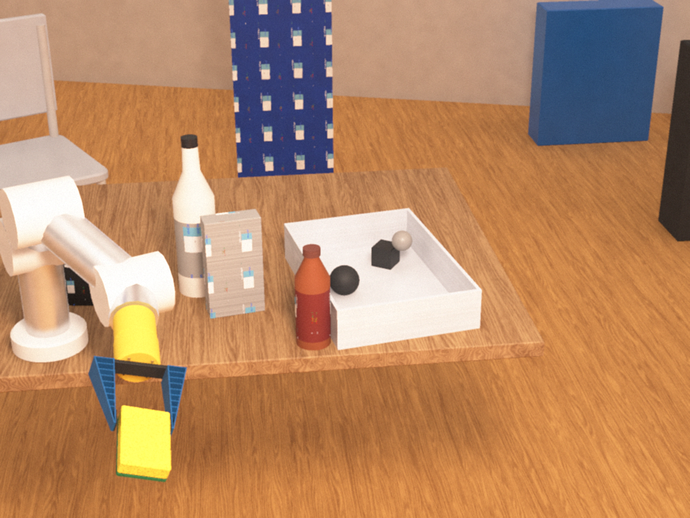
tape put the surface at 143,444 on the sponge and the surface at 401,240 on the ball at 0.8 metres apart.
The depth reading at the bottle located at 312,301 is 1.85 metres.
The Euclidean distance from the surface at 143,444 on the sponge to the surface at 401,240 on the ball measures 0.8 metres.
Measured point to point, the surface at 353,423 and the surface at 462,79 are 2.78 metres apart.
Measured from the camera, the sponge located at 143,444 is 1.48 metres away.
